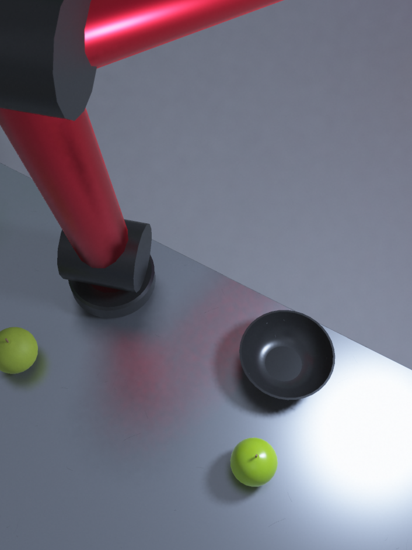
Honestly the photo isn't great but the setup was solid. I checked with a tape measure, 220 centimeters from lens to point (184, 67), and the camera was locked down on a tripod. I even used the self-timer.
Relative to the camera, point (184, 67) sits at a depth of 220 centimeters.
